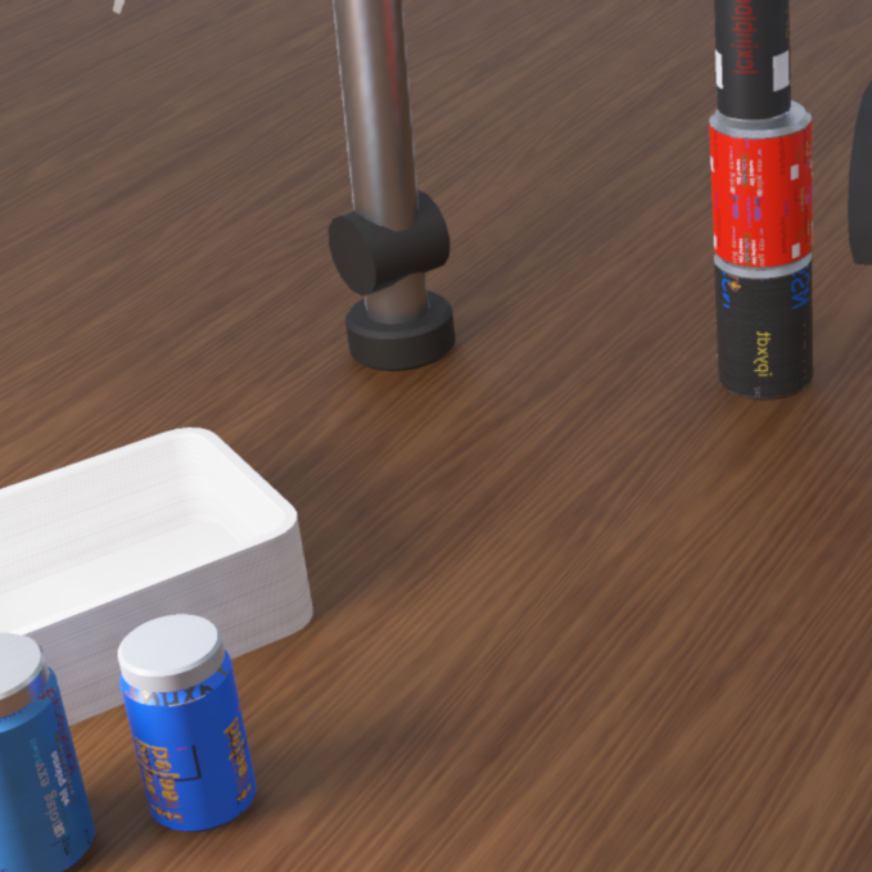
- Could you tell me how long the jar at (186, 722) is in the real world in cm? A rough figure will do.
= 12
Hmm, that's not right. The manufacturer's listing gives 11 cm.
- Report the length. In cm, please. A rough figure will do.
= 11
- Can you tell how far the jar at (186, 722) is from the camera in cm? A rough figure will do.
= 97
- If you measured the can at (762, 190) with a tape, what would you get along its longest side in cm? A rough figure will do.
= 10
